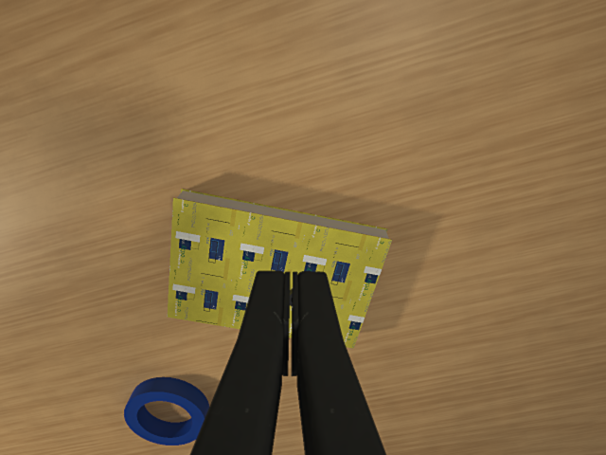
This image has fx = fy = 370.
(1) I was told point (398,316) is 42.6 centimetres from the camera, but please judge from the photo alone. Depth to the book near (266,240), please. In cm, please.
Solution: 38.3 cm or so.
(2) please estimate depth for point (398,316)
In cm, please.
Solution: Its depth is about 45.6 cm.
